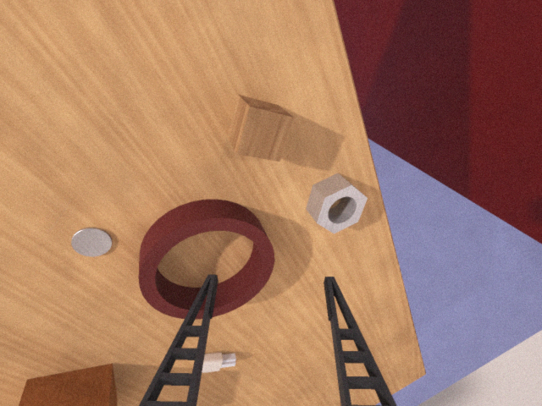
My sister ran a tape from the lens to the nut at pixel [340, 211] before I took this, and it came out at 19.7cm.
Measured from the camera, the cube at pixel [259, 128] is 13.3cm away.
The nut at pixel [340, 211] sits 19.7cm from the camera.
